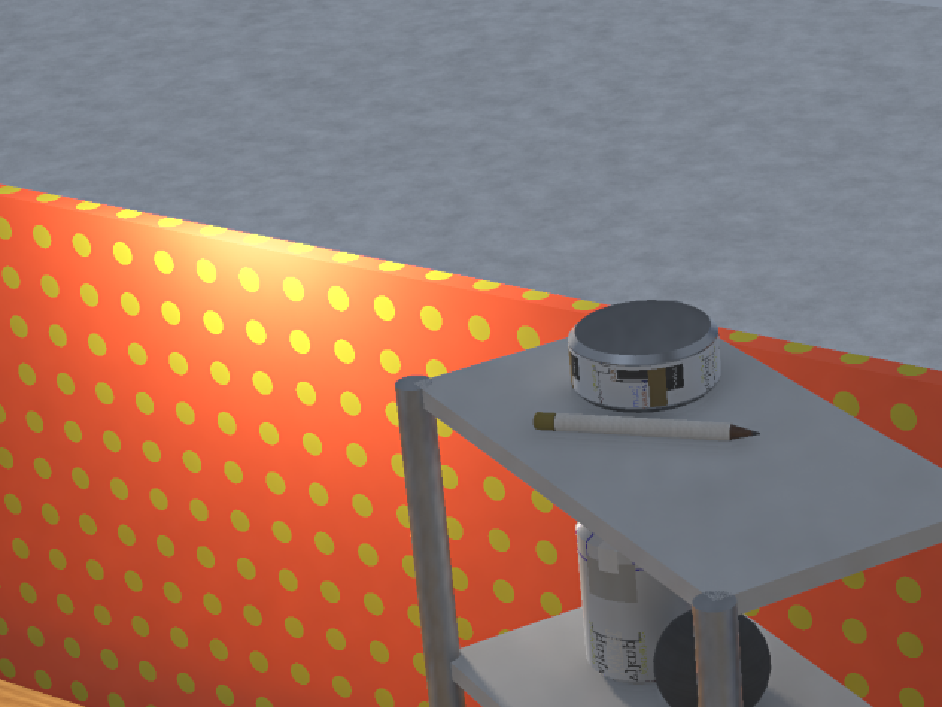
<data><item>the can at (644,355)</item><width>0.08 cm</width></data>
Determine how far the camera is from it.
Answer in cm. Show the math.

0.08 cm can't be right, so I'll go by the picture.
Actual size: about 8.4 cm
Endpoints: (569, 362), (719, 350)
Apparent size = sqrt((719 - 569)^2 + (362 - 350)^2) = 150 px
Focal length: about 2900 px
Depth = focal length * actual size / apparent size = 2900 * 8.4 / 150 = 162.4 cm
